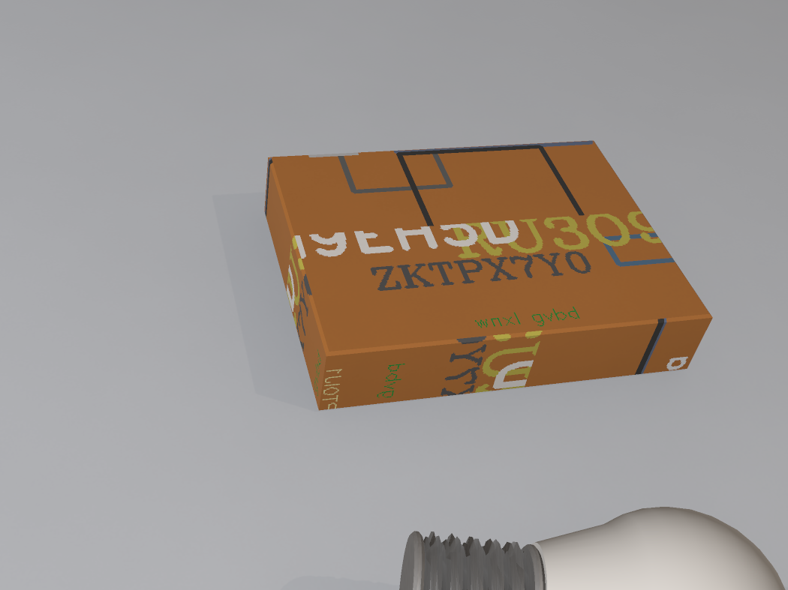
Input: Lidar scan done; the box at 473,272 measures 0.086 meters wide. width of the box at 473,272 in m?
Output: 0.086 meters
